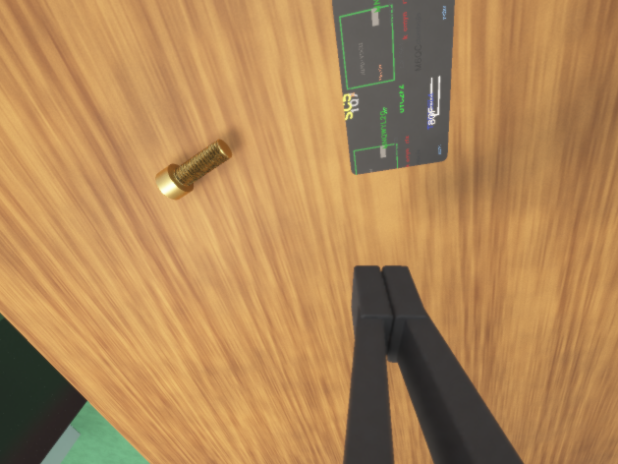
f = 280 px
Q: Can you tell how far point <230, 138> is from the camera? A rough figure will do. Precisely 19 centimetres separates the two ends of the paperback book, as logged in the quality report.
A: roughly 16 centimetres
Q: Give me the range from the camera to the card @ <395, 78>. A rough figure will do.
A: roughly 14 centimetres
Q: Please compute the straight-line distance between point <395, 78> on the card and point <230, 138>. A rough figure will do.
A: roughly 9 centimetres
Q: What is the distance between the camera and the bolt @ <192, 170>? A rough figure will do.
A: roughly 16 centimetres
